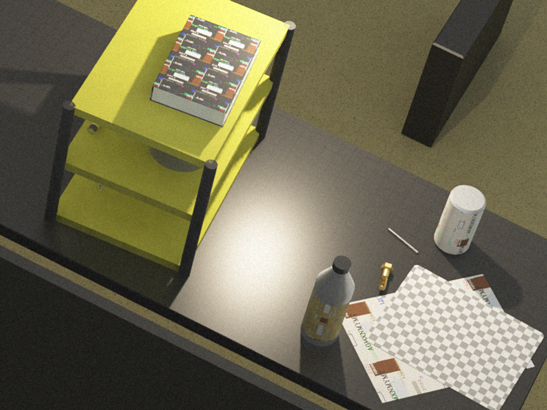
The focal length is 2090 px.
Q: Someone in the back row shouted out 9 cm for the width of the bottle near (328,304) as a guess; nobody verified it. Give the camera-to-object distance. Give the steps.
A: Actual span ≈ 6.5 cm
Opposite edges: (311, 294), (348, 306)
Span in pixels = √((348 − 311)² + (306 − 294)²) = 39 px
Depth = focal length × actual span ÷ span in pixels = 2090 × 6.5 ÷ 39 = 348.3 cm
